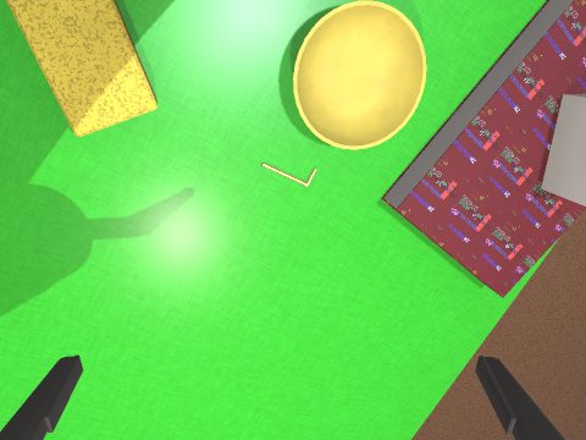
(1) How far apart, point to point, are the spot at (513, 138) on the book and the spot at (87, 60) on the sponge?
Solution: 13.6 inches.
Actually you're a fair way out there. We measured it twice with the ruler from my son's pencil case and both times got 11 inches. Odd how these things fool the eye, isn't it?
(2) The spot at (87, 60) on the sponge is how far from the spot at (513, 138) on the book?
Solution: 11 inches.
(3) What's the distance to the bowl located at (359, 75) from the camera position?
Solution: 11.9 inches.
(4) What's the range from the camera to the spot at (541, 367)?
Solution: 49.2 inches.
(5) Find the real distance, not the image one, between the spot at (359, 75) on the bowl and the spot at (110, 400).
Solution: 11.8 inches.
